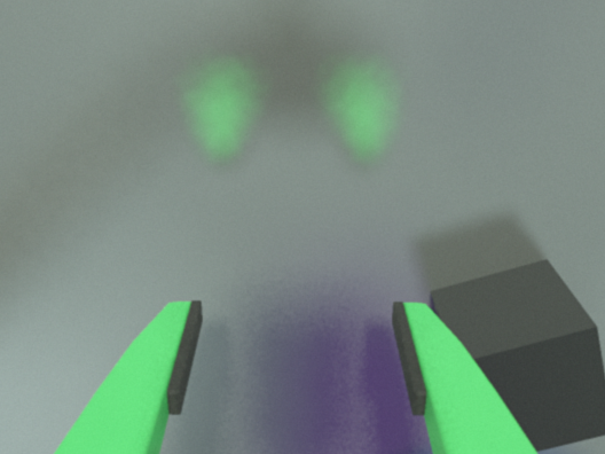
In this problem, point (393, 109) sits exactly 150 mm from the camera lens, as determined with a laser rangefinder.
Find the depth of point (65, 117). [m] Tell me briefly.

That's 0.15 m.

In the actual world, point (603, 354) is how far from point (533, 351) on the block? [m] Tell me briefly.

0.049 m

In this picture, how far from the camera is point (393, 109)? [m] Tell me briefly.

It's 0.15 m away.

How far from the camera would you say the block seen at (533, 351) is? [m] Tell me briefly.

0.142 m.

